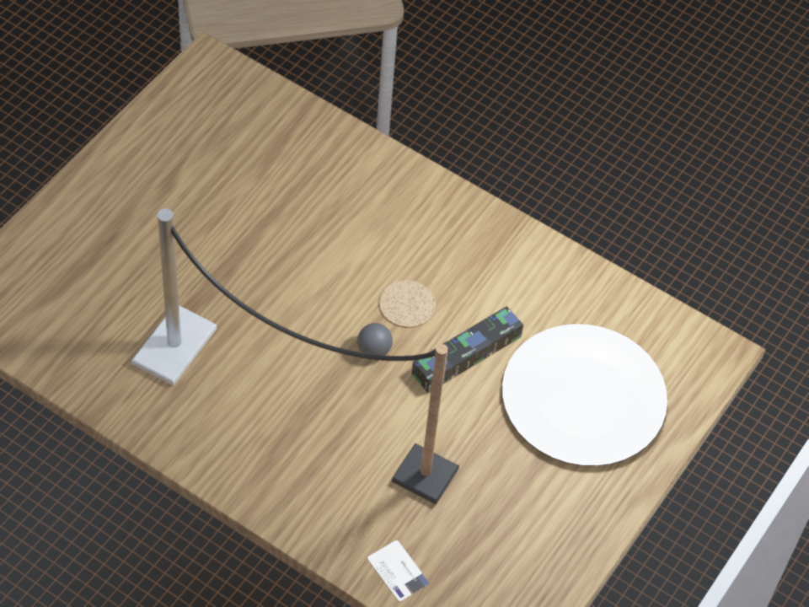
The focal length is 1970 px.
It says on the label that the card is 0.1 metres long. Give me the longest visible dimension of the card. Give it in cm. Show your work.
Real size ≈ 10.0 cm (given)
So the length is 10.0 cm.
